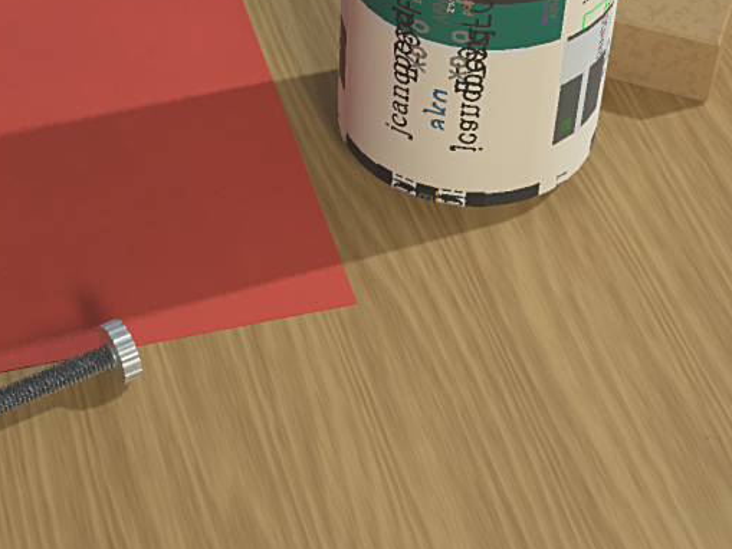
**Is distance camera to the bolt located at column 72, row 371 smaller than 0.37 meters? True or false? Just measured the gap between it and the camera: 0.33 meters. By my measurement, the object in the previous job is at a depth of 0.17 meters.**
true

